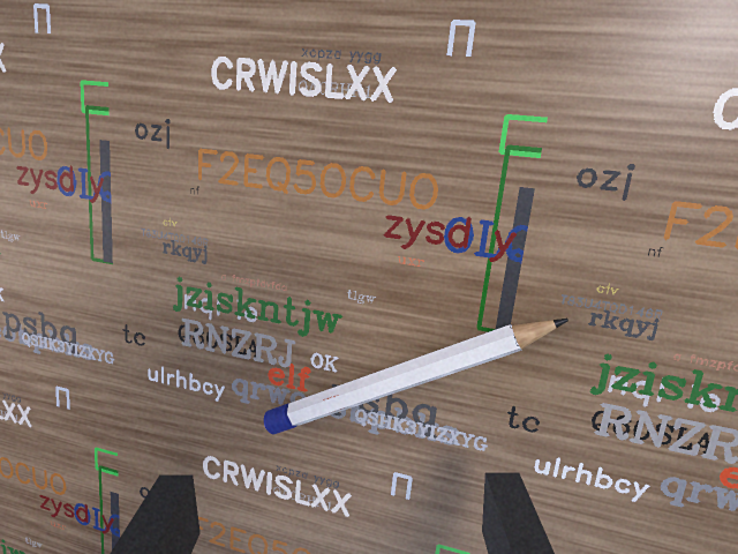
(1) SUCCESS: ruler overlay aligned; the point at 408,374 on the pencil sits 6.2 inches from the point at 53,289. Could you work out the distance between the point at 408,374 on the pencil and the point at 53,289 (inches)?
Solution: 6.2
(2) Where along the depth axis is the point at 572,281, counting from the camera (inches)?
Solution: 6.2
